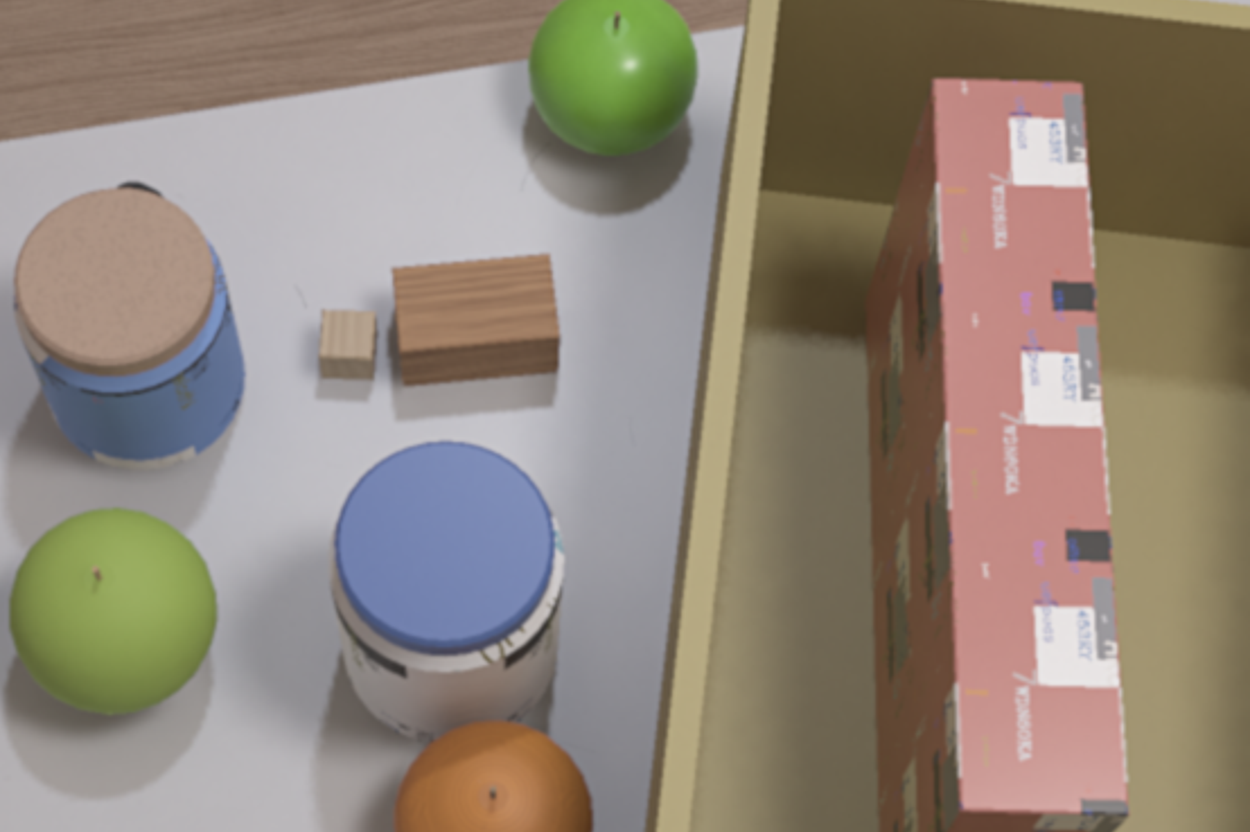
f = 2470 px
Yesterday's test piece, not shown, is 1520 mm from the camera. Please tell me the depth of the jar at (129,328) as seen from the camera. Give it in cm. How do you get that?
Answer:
True size ~ 8.1 cm
Edge pixels: (30, 357), (228, 300)
Apparent size = sqrt((228 - 30)**2 + (357 - 300)**2) = 206 px
Depth = focal length * true size / apparent size = 2470 * 8.1 / 206 = 97.1 cm
